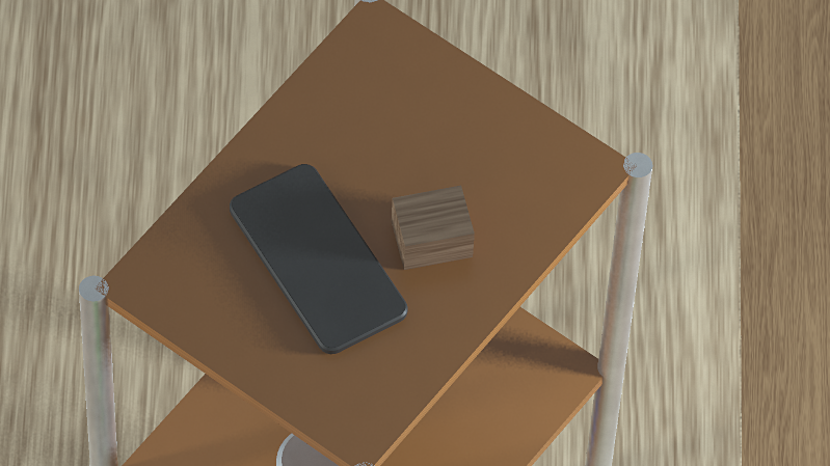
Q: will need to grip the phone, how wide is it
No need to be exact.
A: Around 7 centimetres
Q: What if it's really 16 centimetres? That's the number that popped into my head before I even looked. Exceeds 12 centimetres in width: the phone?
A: No
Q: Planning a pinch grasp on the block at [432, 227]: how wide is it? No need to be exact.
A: Around 6 centimetres
